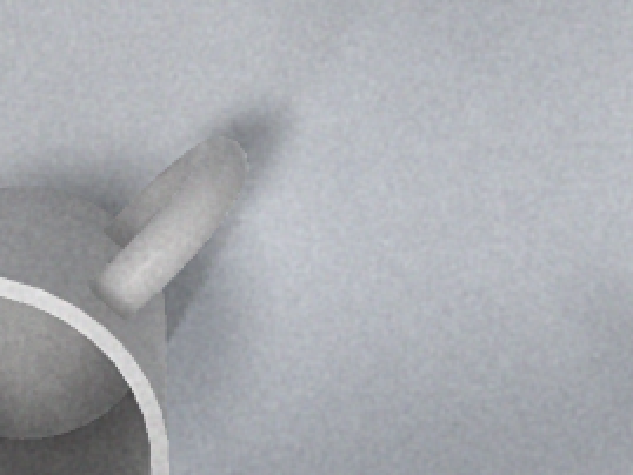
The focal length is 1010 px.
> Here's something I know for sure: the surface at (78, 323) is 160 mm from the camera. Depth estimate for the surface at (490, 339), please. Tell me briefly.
The depth is 270 mm.
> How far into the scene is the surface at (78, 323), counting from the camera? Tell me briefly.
It's 160 mm away.
